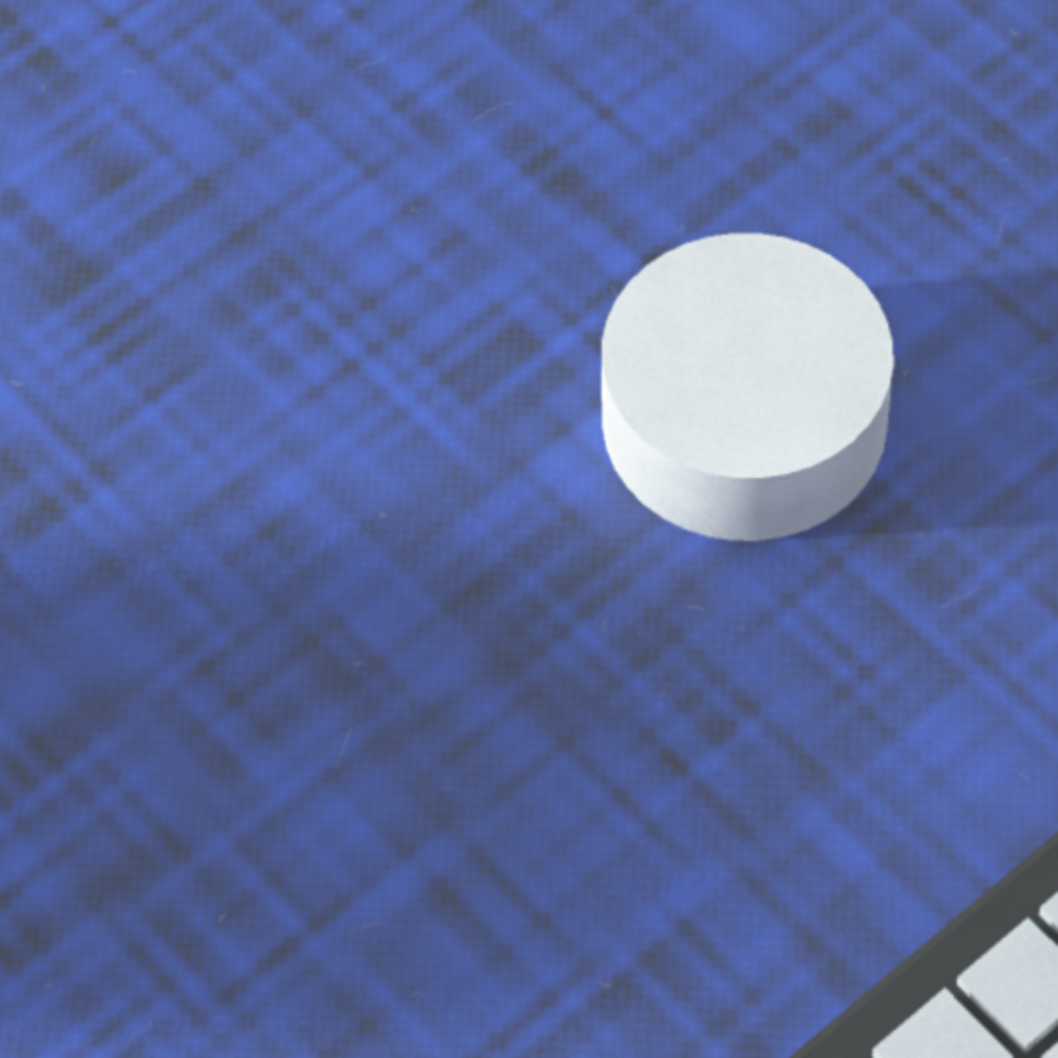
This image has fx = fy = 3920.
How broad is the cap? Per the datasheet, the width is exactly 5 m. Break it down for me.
5 m can't be right, so I'll go by the picture.
Distance ≈ 70.1 cm
Edges: (603, 386), (889, 386)
Span in the image = 889 − 603 = 286 px
True span = distance × span in the image ÷ focal length = 70.1 × 286 ÷ 3920 = 5.1 cm
